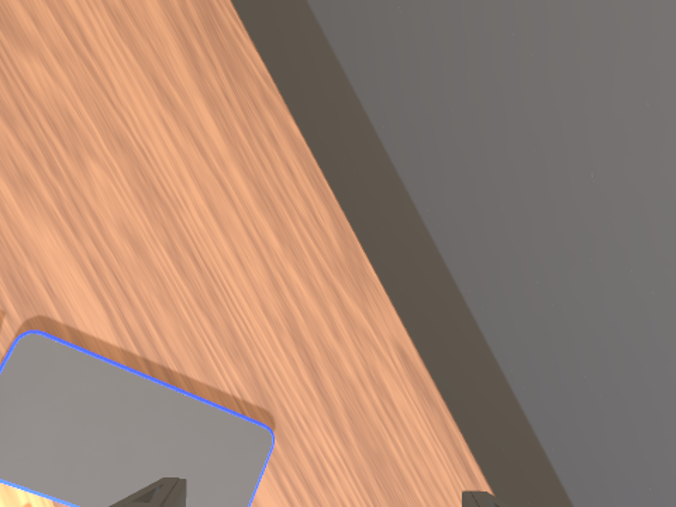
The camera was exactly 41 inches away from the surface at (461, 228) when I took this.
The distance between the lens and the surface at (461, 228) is 41 inches.
